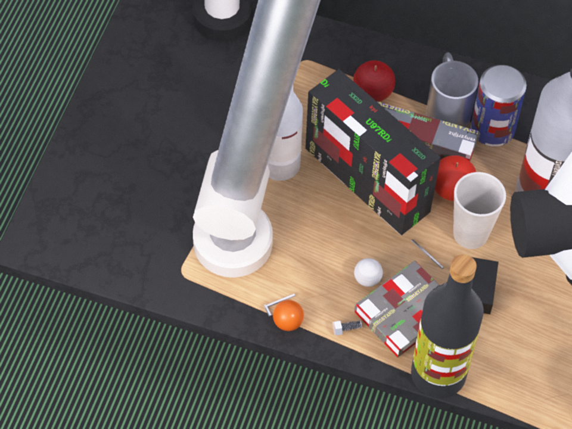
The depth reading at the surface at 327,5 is 9 feet.
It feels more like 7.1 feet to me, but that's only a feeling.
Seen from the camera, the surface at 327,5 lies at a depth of 9 feet.
